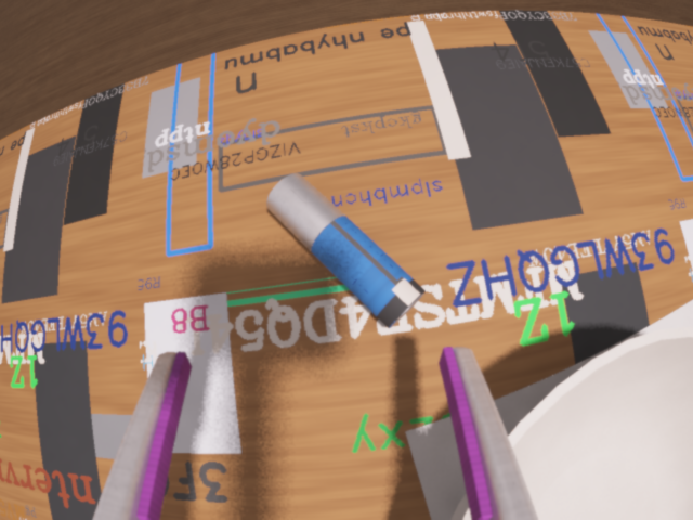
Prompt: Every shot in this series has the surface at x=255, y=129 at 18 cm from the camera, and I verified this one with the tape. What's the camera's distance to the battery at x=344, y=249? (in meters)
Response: 0.141

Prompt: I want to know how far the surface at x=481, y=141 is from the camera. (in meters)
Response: 0.167

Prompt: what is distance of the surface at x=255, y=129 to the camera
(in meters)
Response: 0.18

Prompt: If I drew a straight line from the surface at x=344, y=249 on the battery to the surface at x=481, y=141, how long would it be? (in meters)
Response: 0.083

